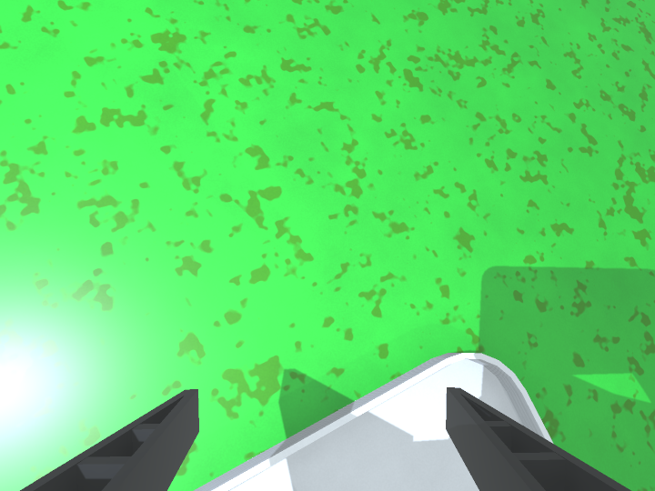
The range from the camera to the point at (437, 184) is 215 millimeters.
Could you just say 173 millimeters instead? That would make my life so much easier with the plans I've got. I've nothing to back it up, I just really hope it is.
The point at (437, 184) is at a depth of 215 millimeters.
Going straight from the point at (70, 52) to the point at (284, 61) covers 103 millimeters.
